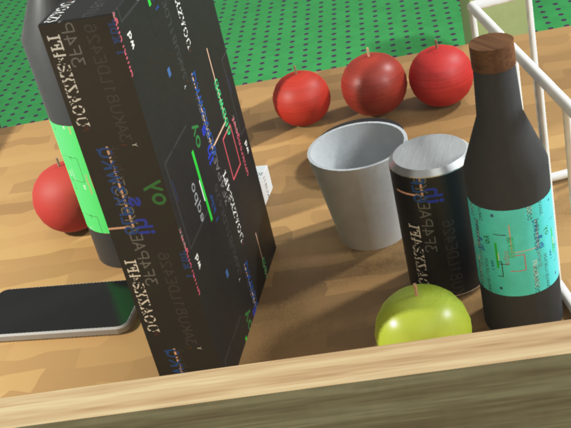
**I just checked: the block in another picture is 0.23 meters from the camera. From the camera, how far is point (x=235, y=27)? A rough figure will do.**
3.41 meters

